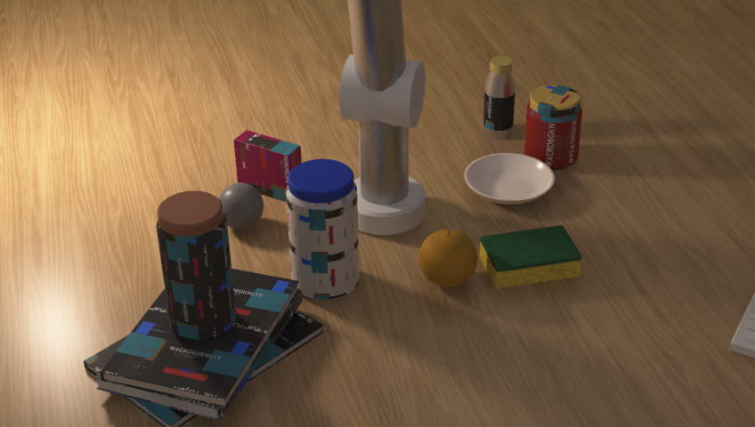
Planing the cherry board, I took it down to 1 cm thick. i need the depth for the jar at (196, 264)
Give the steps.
True size ≈ 7.0 cm
Edges: (162, 269), (230, 261)
Size in the image = √((230 - 162)² + (269 - 261)²) = 68 px
Focal length ≈ 1230 px
Distance = focal length × true size / size in the image = 1230 × 7.0 / 68 = 126.6 cm
